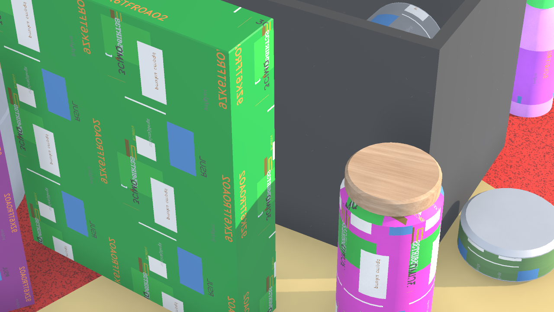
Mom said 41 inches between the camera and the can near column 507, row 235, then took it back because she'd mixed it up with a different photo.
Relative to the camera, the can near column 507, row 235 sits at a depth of 35 inches.
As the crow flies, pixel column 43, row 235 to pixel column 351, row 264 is 11 inches.
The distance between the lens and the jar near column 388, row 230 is 30 inches.
